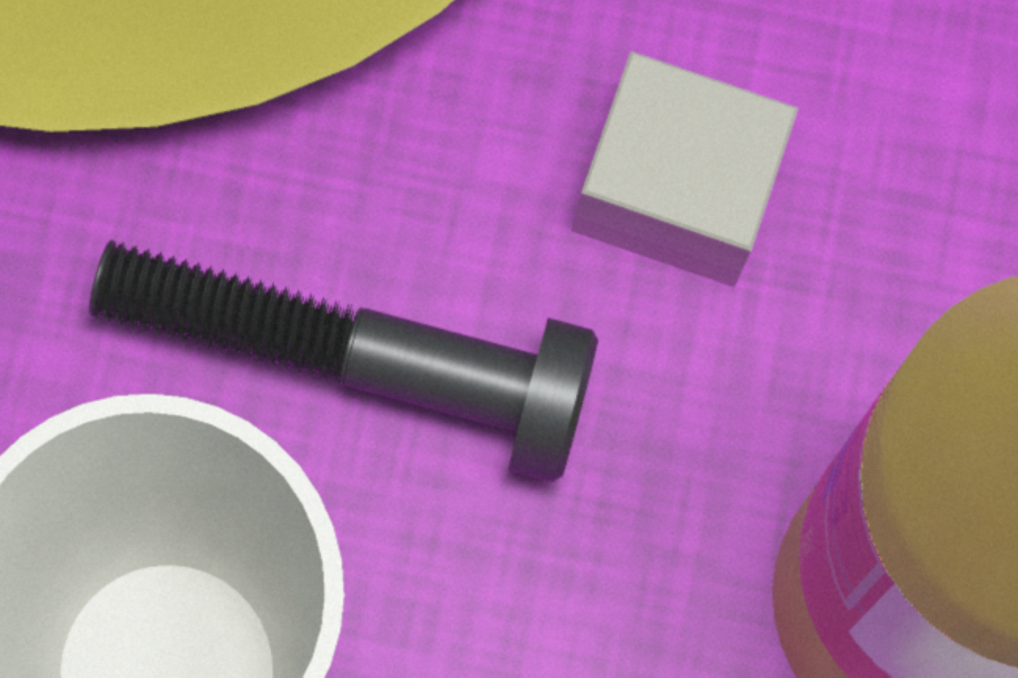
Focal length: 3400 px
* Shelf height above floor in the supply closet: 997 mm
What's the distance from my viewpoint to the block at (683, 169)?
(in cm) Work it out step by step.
Physical size ≈ 3.4 cm
Edge pixels: (600, 141), (768, 197)
Size in the image = √((768 − 600)² + (197 − 141)²) = 177 px
Distance = focal length × physical size ÷ size in the image = 3400 × 3.4 ÷ 177 = 65.3 cm
